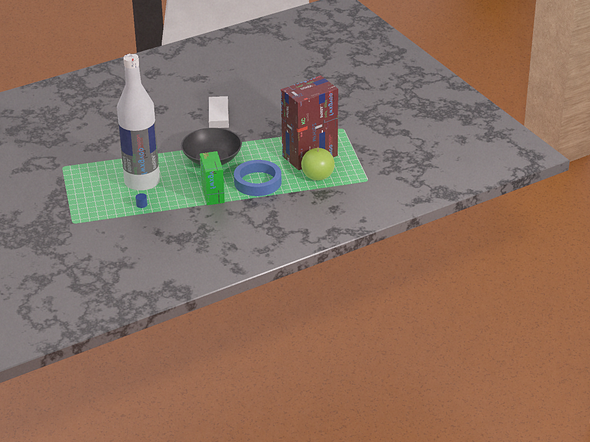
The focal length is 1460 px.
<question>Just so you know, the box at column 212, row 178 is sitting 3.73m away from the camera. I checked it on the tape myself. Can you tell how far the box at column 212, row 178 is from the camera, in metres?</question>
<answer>3.73m</answer>
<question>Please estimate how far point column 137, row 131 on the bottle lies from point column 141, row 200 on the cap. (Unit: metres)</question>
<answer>0.18m</answer>
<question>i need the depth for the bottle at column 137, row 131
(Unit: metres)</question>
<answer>3.73m</answer>
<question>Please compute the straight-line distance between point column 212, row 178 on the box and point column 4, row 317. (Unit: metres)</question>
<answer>0.65m</answer>
